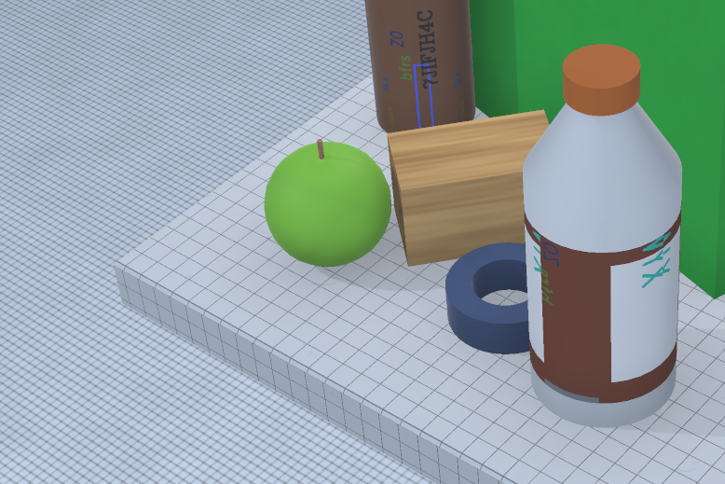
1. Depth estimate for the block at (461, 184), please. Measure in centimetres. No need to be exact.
Around 84 centimetres.
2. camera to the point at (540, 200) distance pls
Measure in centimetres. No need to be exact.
Around 71 centimetres.
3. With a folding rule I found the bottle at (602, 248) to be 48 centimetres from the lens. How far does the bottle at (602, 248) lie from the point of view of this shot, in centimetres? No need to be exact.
48 centimetres.
